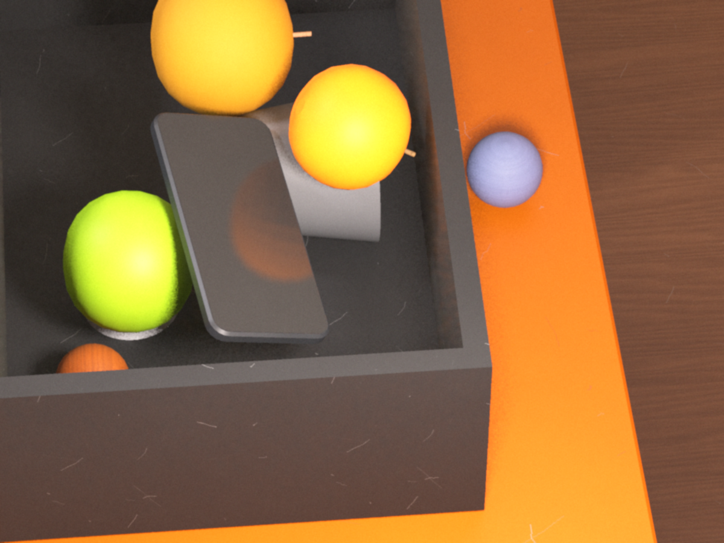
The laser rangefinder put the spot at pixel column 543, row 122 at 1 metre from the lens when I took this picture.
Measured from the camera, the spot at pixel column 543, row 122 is 1 metre away.
